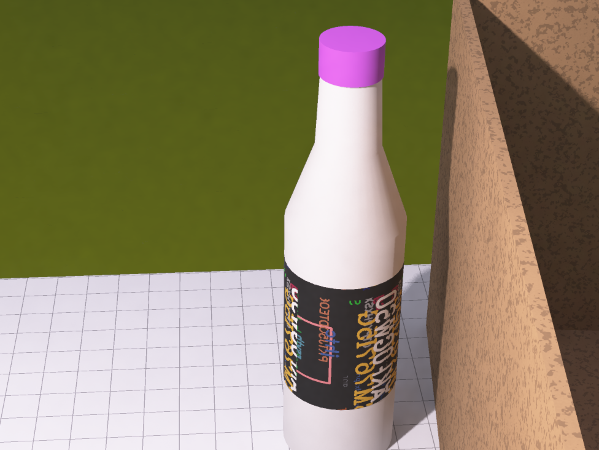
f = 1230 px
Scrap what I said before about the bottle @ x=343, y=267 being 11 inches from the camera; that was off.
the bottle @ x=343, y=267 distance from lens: 23 inches
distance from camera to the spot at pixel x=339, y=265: 23 inches
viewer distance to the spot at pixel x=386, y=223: 23 inches
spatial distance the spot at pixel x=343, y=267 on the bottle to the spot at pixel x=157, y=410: 7 inches
